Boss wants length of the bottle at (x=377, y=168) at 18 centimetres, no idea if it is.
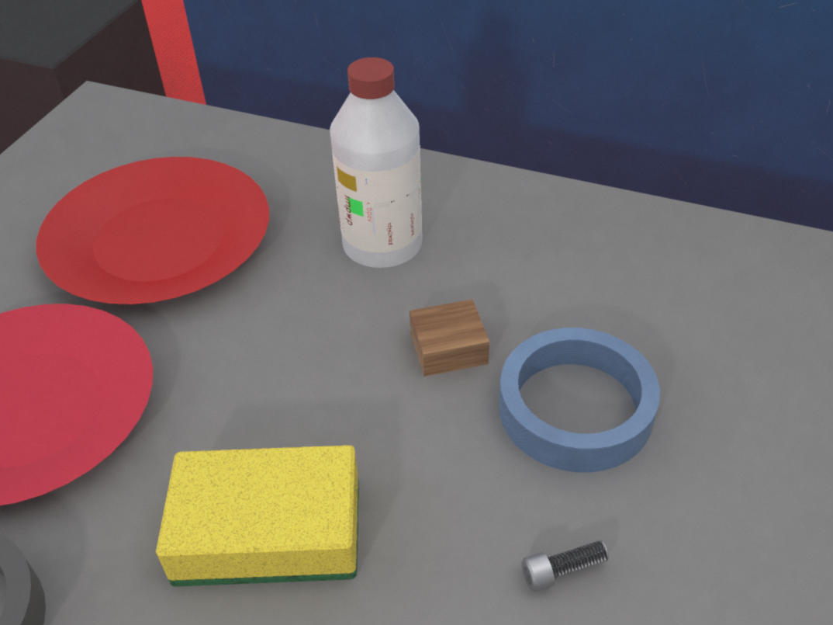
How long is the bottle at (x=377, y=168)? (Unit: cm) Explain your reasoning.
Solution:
Depth ≈ 62.8 cm
Edge pixels: (372, 57), (379, 267)
Size in the image = sqrt((379 - 372)^2 + (267 - 57)^2) = 210 px
Focal length ≈ 900 px
Physical size = depth * size in the image / focal length = 62.8 * 210 / 900 = 14.7 cm
